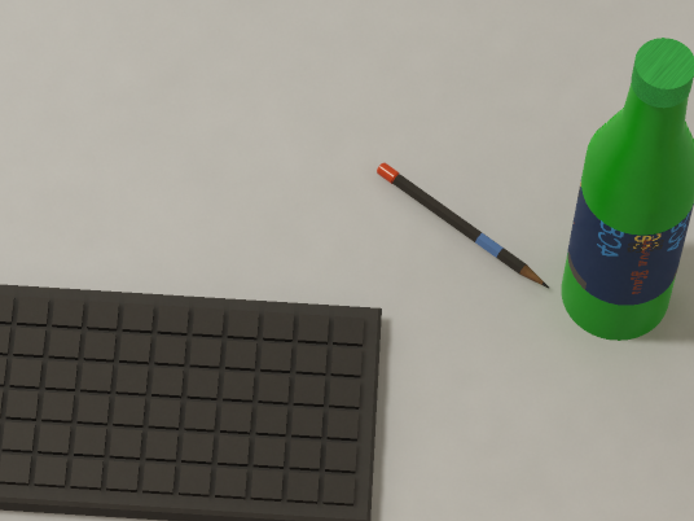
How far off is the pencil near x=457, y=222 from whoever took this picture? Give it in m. 1.78
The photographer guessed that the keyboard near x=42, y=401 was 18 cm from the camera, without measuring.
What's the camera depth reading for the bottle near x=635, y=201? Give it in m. 1.63
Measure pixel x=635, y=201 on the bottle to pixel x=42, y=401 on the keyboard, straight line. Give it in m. 0.34
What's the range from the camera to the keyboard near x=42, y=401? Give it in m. 1.71
